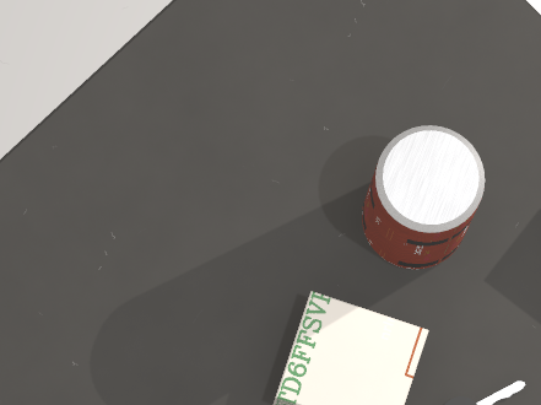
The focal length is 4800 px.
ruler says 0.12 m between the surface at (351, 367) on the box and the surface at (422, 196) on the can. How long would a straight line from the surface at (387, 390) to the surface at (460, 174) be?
It comes to 0.14 m.
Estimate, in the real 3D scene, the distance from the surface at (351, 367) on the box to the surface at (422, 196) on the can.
I get 0.12 m.
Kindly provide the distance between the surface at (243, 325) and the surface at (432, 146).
It comes to 0.17 m.
